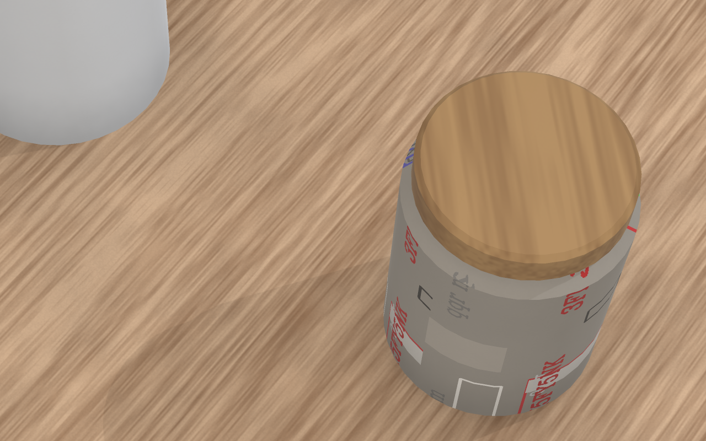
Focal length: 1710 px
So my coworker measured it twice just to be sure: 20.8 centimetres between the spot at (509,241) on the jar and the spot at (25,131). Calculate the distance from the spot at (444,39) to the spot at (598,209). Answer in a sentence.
From the spot at (444,39) to the spot at (598,209) it is 17.5 centimetres.
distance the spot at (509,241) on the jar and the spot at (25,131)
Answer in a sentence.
Taking depth into account, the spot at (509,241) on the jar and the spot at (25,131) are 20.8 centimetres apart.
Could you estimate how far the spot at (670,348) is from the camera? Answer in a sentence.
Measured from the camera, the spot at (670,348) is 58.3 centimetres away.
